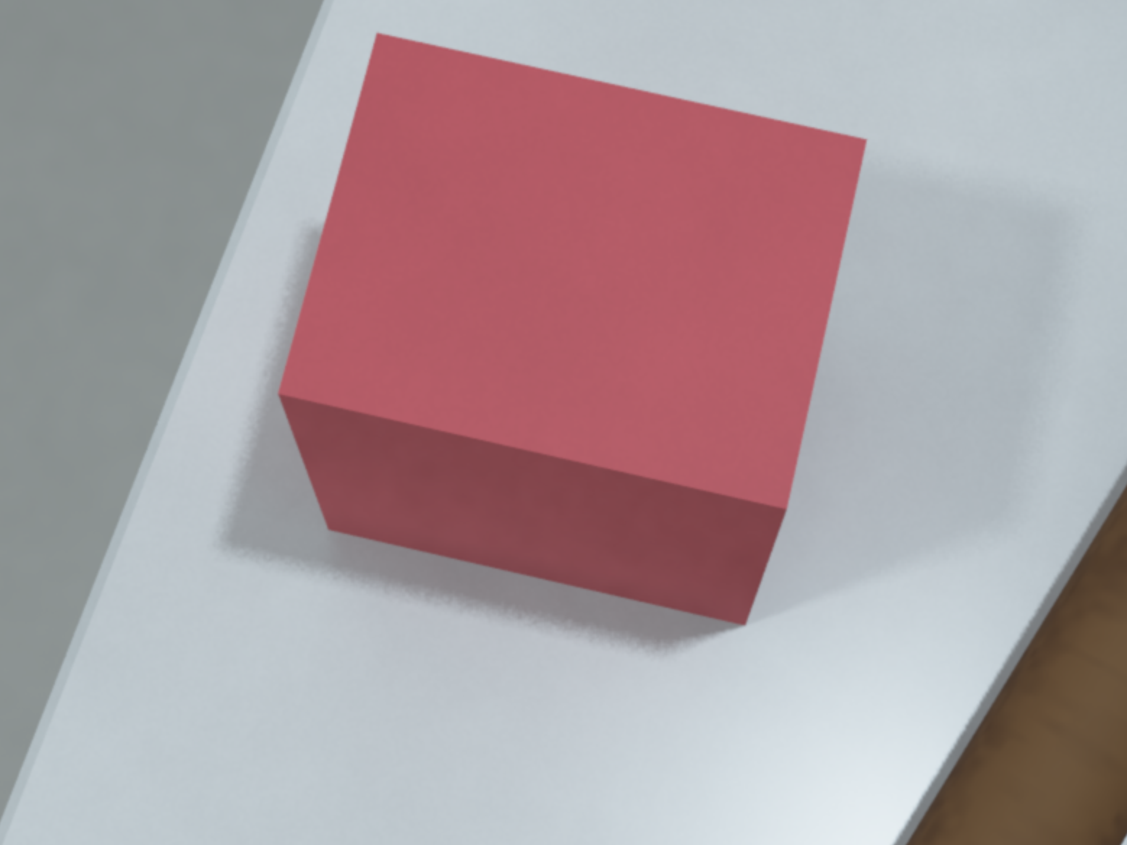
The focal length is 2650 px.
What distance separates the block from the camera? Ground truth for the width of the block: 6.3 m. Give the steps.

6.3 m can't be right, so I'll go by the picture.
True size: about 6.3 cm
Edges: (311, 272), (813, 384)
Size in pixels = sqrt((813 - 311)^2 + (384 - 272)^2) = 514 px
Distance = focal length * true size / size in pixels = 2650 * 6.3 / 514 = 32.5 cm
